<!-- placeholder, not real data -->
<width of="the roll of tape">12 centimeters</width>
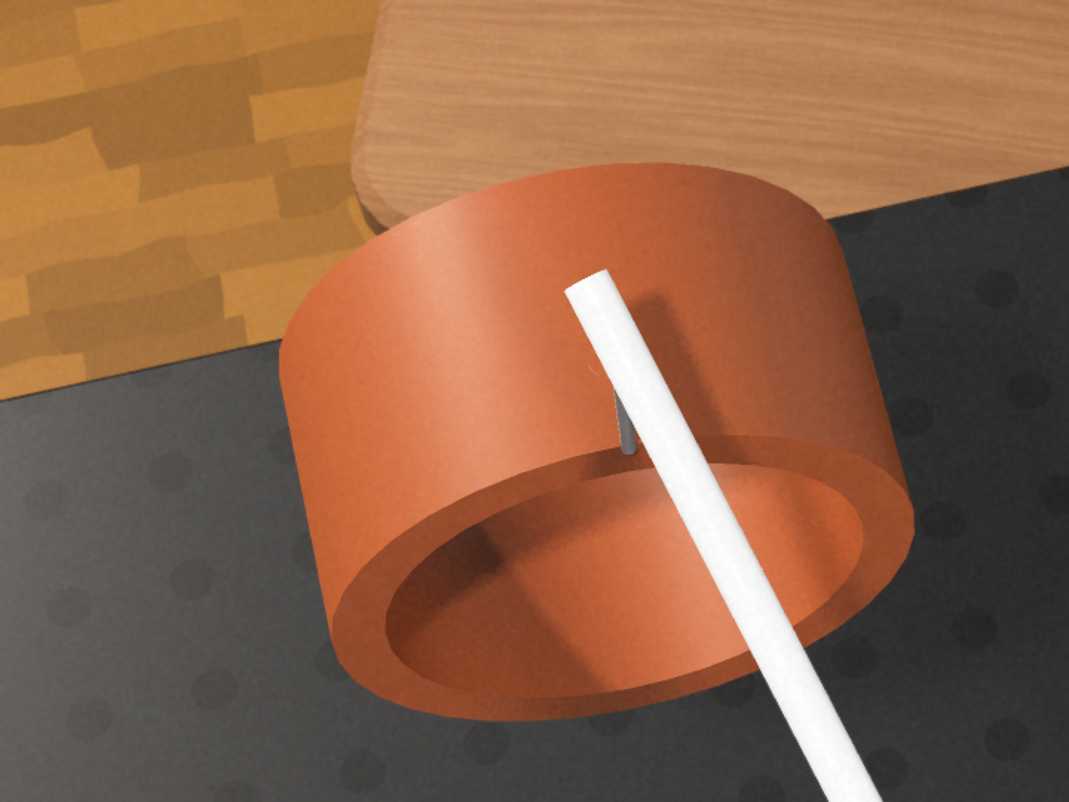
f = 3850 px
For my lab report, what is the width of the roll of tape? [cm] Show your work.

Depth ≈ 59.3 cm
Endpoints: (305, 501), (877, 379)
Size in pixels = √((877 - 305)² + (501 - 379)²) = 585 px
True size = depth × size in pixels / focal length = 59.3 × 585 / 3850 = 9.0 cm
